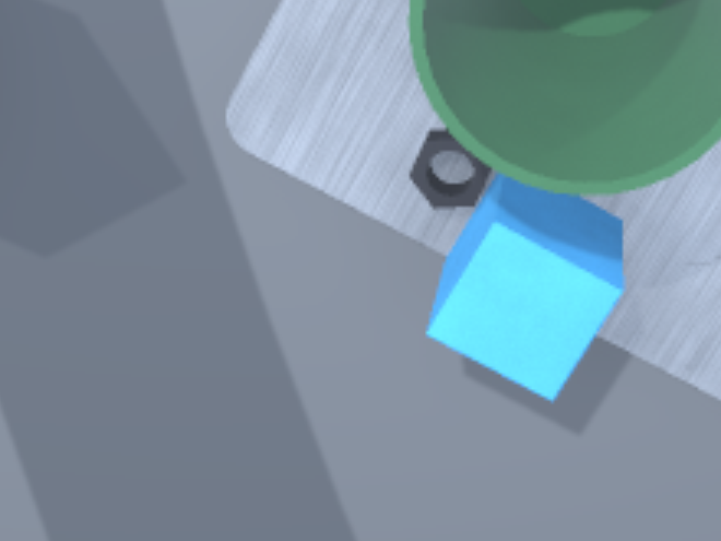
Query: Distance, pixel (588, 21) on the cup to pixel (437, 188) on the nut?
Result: 61 mm
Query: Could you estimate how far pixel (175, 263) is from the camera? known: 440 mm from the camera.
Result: 440 mm
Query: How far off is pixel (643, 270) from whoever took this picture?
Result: 420 mm
